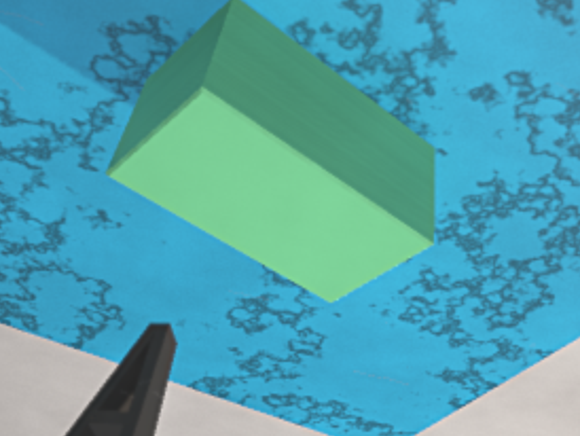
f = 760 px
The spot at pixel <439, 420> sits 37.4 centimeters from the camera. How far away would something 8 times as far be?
299.2 centimeters.
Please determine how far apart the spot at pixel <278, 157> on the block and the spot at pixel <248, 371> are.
18.6 centimeters.
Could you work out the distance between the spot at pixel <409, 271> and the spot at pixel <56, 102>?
13.5 centimeters.
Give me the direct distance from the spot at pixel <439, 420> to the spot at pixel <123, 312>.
15.6 centimeters.
